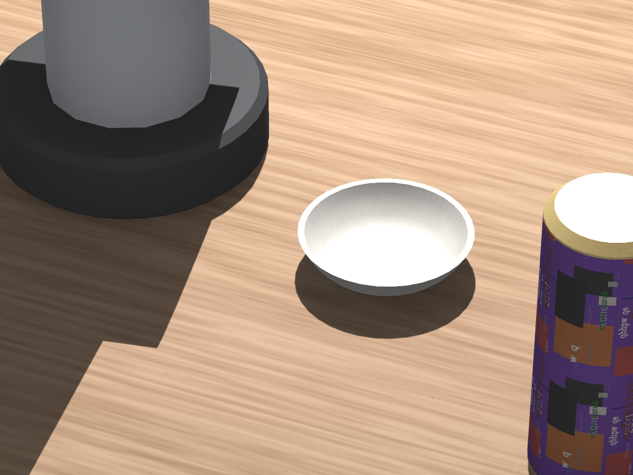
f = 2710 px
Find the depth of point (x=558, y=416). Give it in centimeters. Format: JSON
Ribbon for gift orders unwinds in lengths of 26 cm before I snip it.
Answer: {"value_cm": 109}
